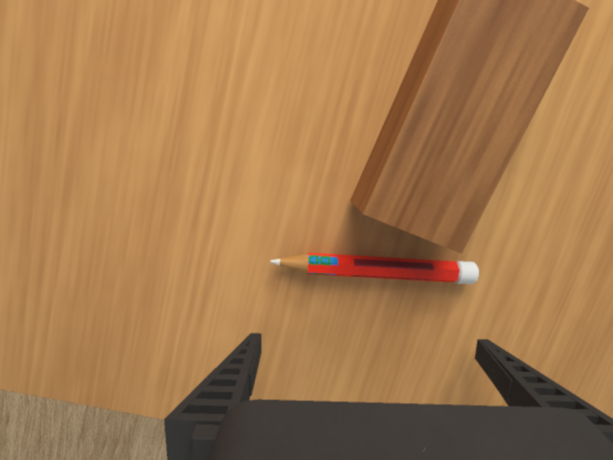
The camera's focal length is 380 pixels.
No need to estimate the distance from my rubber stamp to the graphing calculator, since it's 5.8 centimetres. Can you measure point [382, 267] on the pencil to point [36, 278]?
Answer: 15.7 centimetres.
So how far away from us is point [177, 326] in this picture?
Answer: 18.3 centimetres.
